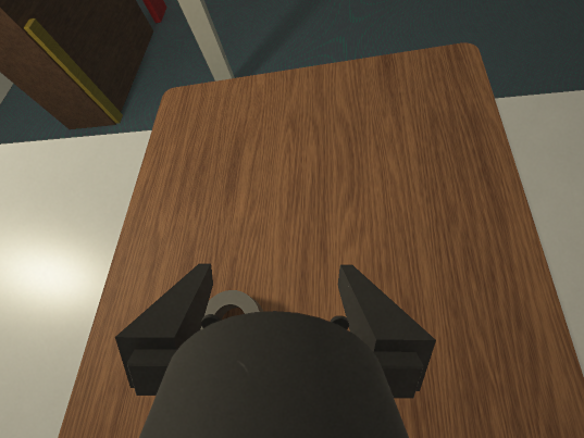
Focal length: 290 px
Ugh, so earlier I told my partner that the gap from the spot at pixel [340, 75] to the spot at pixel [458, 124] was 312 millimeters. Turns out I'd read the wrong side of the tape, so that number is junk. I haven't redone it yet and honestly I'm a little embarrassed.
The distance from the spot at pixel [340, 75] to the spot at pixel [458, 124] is 153 millimeters.
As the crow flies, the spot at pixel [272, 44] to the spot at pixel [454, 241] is 1840 millimeters.
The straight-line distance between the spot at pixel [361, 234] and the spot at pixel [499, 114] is 193 millimeters.
